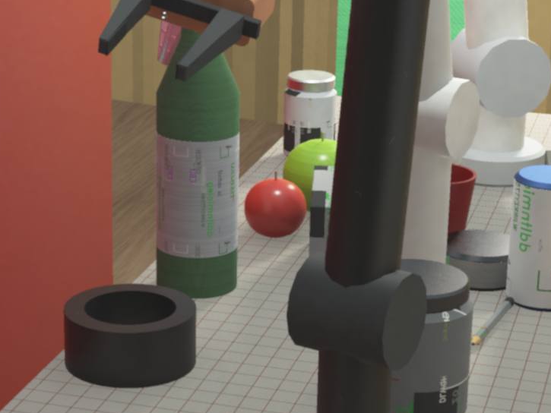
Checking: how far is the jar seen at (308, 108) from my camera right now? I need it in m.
1.848 m
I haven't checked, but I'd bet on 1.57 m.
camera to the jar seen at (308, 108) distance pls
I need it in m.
1.848 m
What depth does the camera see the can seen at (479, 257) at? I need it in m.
1.472 m
